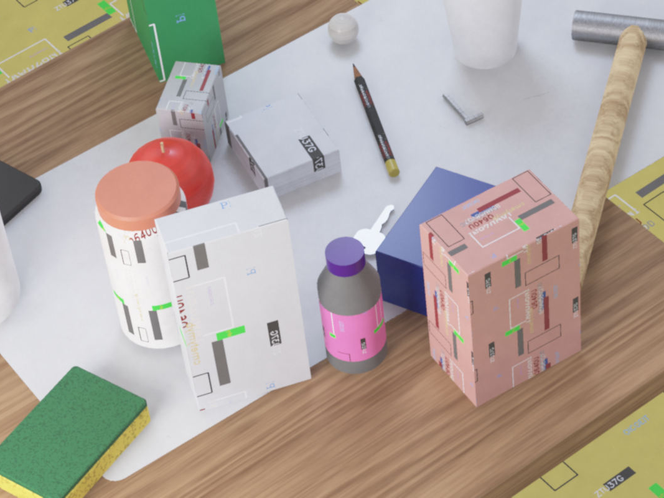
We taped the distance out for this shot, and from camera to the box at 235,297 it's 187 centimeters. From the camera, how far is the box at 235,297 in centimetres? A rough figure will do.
187 centimeters.
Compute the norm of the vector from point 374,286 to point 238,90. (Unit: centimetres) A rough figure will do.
39 centimeters.
